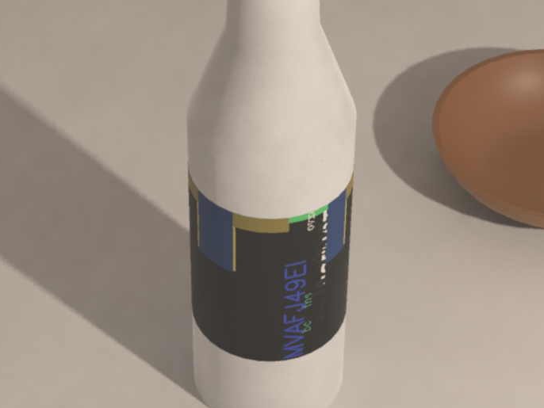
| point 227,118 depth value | 632 mm |
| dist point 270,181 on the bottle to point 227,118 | 26 mm |
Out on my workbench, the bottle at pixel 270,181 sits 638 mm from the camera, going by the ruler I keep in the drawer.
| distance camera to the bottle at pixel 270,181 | 638 mm |
